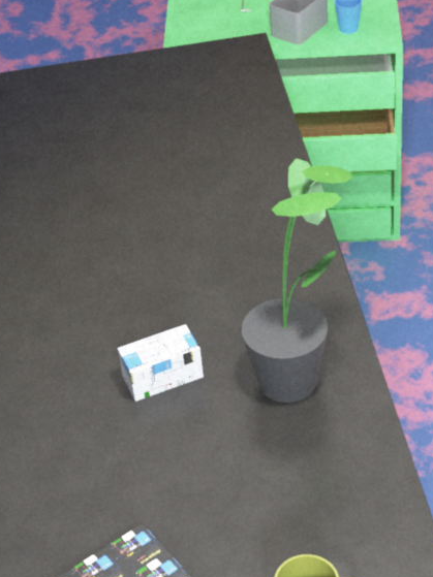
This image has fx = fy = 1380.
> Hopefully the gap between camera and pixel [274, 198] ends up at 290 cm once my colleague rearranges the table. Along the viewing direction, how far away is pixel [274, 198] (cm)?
270
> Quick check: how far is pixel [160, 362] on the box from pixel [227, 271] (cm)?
32
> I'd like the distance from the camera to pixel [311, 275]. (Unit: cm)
216
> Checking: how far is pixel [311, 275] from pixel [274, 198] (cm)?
56
